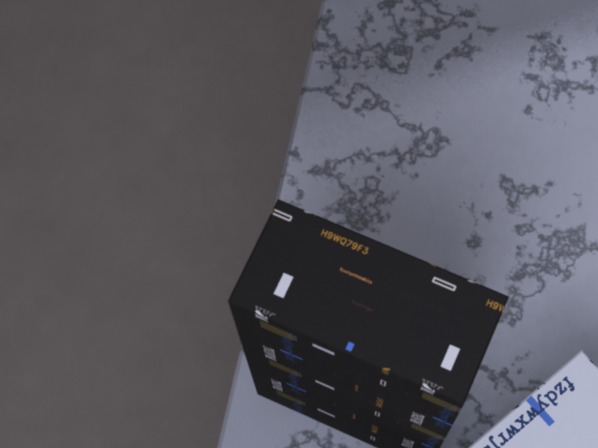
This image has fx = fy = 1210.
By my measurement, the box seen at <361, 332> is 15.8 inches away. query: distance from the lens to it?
15.8 inches
